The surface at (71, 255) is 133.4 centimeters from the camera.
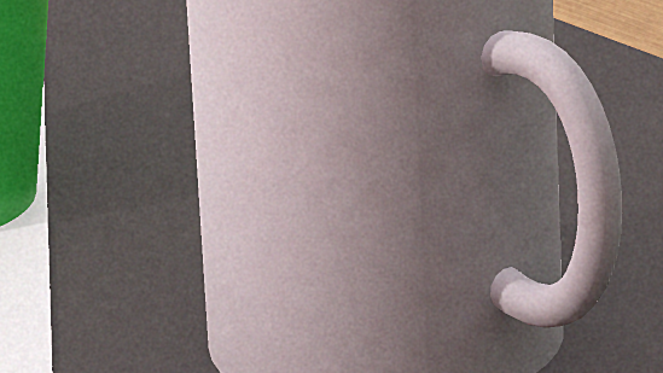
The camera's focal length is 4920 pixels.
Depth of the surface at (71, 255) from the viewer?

133.4 centimeters.

